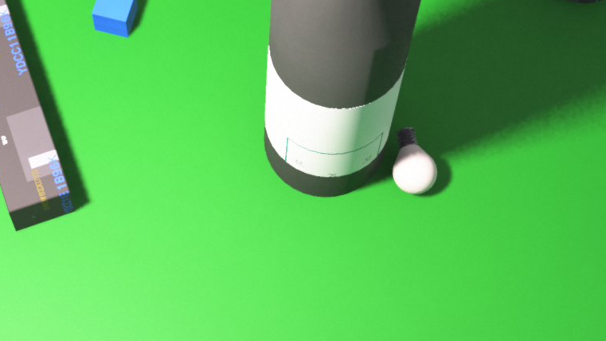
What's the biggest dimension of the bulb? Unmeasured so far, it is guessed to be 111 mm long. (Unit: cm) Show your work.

Depth ~ 104.5 cm
Edges: (414, 129), (414, 194)
Size in the image = 194 - 129 = 65 px
Focal length ~ 1480 px
Physical size = depth * size in the image / focal length = 104.5 * 65 / 1480 = 4.6 cm
